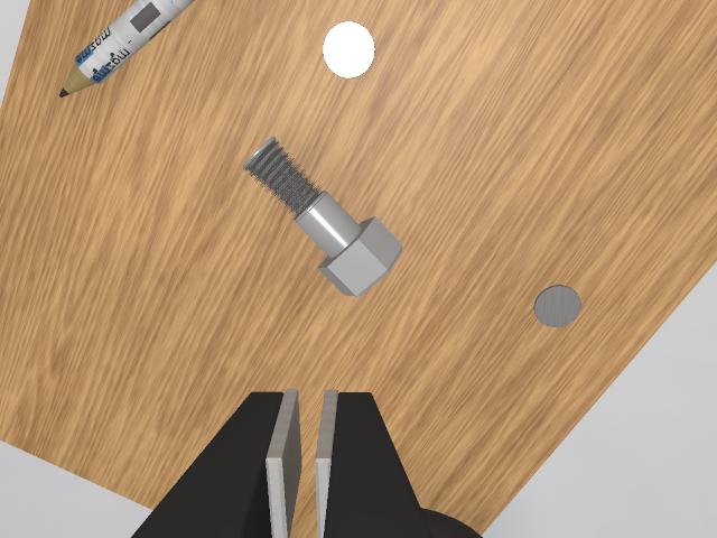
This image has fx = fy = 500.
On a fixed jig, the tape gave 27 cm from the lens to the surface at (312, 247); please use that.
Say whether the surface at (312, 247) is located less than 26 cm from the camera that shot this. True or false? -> false
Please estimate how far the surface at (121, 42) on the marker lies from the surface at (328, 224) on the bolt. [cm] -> 13
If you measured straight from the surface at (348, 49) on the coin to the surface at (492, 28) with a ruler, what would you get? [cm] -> 7
